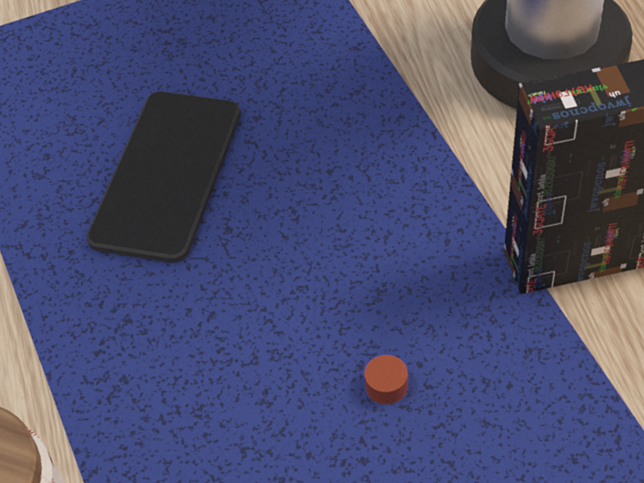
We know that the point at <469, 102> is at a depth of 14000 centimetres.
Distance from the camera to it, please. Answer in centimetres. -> Roughly 88.5 centimetres. The 14000 centimetres figure must have the wrong number or unit.
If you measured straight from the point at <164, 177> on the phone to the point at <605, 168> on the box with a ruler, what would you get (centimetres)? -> 30.6 centimetres
